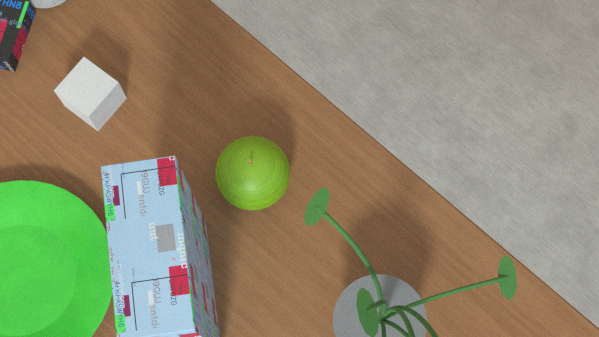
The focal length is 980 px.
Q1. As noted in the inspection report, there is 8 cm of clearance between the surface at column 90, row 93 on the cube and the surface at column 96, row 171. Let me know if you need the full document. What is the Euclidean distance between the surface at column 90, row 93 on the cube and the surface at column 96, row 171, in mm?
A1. 80 millimetres

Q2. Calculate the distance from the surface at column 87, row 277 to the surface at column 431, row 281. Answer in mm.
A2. 331 millimetres

